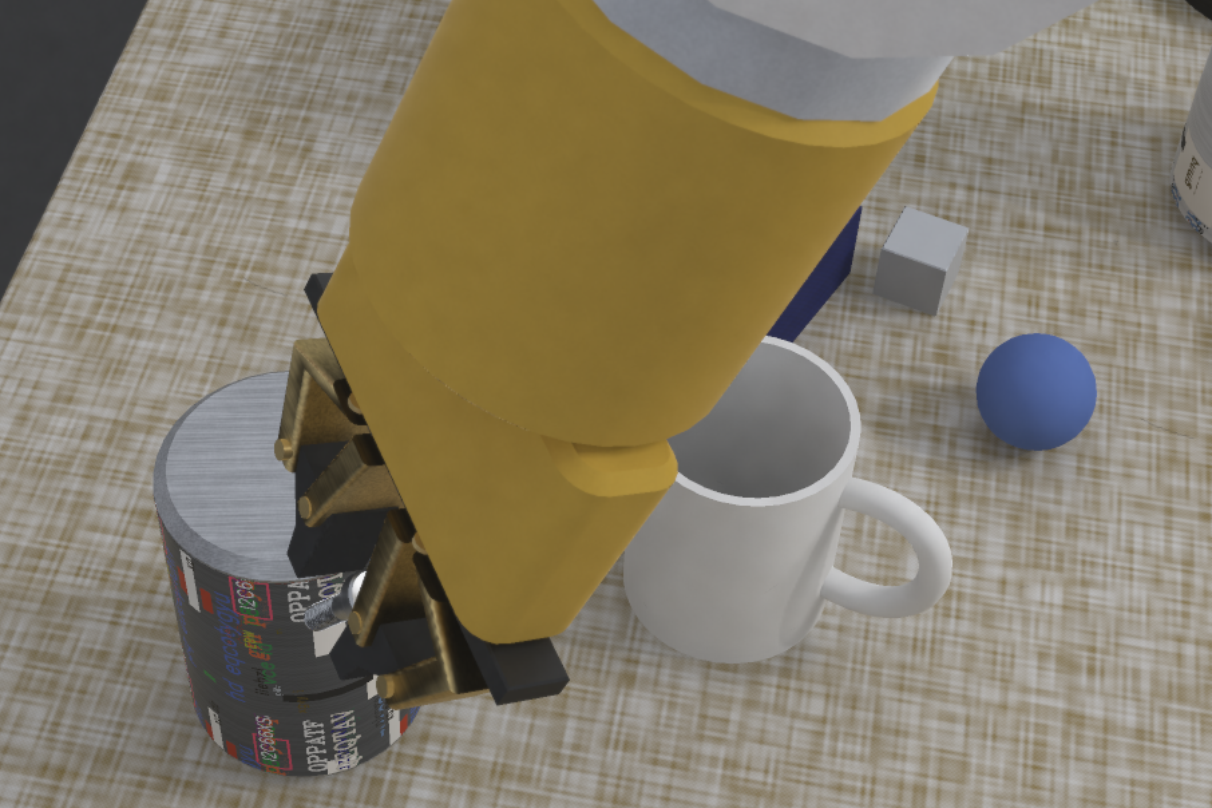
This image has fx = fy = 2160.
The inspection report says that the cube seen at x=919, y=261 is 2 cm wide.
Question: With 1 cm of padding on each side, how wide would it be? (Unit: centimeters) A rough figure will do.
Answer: 4 cm

